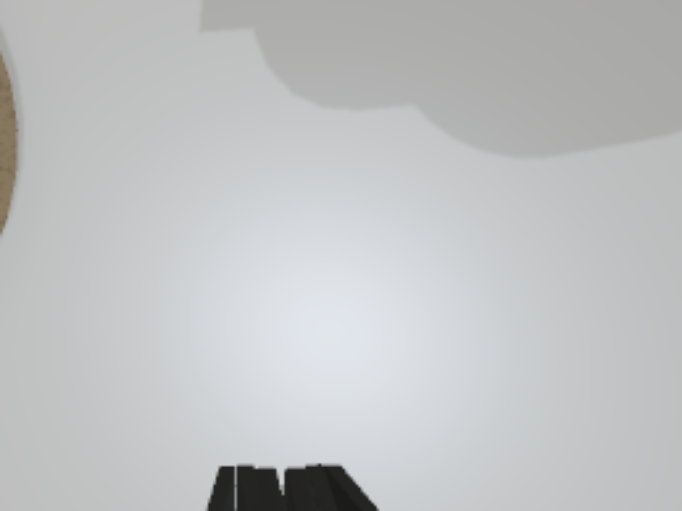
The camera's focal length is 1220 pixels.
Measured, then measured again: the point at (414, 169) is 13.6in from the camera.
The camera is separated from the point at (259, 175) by 12.9in.
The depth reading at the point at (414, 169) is 13.6in.
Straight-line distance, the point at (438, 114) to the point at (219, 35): 2.6in.
